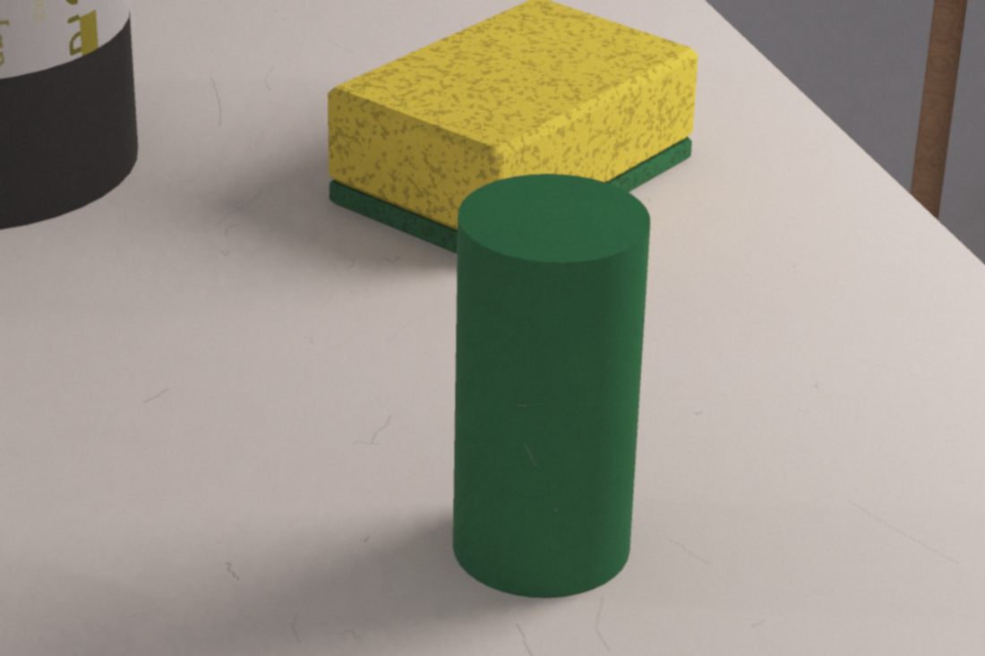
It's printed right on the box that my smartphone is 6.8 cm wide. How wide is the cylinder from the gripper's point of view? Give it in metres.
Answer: 0.035 m
